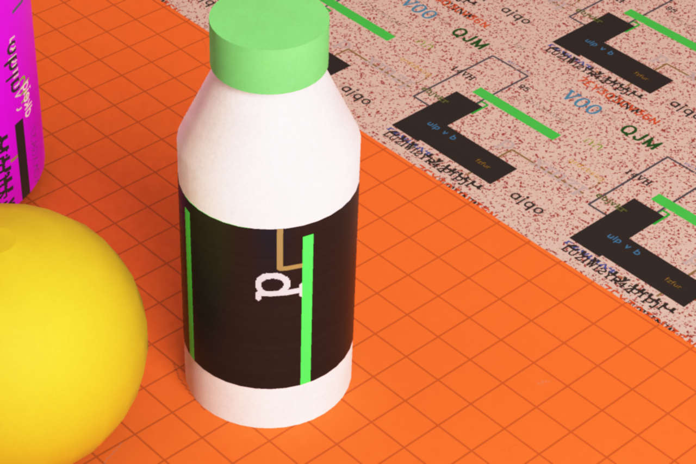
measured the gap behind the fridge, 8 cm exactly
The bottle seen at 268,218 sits 46.4 cm from the camera.
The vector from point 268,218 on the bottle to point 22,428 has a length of 8.1 cm.
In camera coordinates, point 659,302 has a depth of 164.2 cm.
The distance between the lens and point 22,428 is 45.5 cm.
